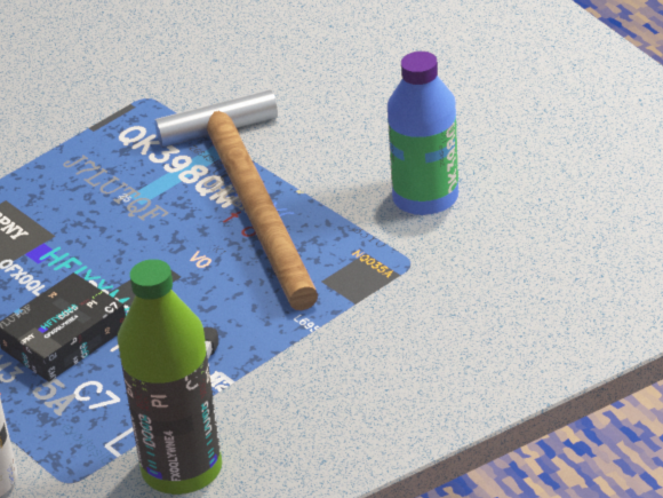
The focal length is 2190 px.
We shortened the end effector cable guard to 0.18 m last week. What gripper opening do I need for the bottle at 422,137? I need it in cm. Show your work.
Distance from the camera ≈ 184.1 cm
Edges: (389, 134), (456, 131)
Span in the image = √((456 − 389)² + (134 − 131)²) = 67 px
Physical span = distance from the camera × span in the image / focal length = 184.1 × 67 / 2190 = 5.6 cm
